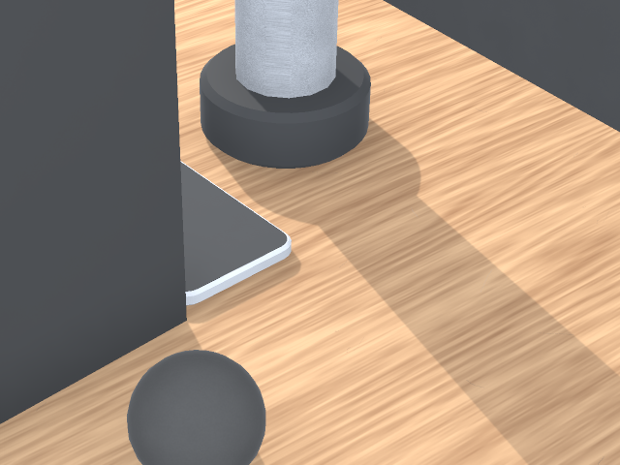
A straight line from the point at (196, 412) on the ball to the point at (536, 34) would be 49.9 cm long.
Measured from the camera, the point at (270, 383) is 59.8 cm away.
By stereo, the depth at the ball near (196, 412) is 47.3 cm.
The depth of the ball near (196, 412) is 47.3 cm.
